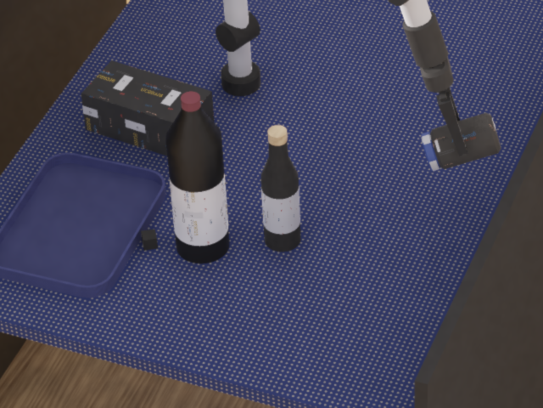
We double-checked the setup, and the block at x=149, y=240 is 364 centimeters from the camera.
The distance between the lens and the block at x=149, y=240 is 364 centimeters.
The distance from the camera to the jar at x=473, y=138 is 353 centimeters.
